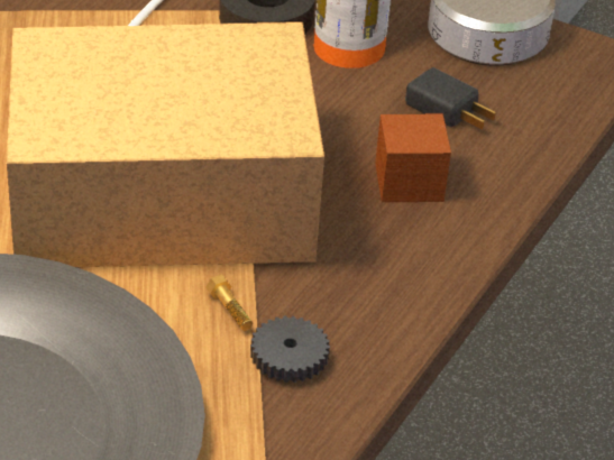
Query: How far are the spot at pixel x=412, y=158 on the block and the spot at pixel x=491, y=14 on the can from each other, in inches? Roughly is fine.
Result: About 7 in.
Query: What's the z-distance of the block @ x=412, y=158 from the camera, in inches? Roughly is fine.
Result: About 43 in.
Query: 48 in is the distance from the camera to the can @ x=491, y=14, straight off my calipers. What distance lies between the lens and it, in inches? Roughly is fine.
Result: 48 in.
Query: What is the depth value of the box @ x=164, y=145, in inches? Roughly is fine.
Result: About 40 in.
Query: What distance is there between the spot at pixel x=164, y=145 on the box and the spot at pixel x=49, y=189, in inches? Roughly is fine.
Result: About 3 in.
